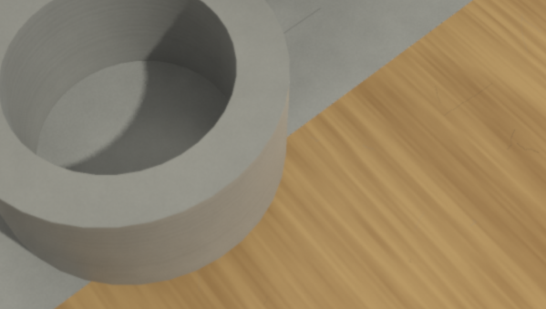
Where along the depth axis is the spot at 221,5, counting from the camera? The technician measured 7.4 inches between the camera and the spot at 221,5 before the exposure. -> 7.4 inches
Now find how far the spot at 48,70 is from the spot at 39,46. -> 0.4 inches
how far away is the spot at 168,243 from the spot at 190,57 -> 2.5 inches
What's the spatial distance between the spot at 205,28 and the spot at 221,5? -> 0.5 inches
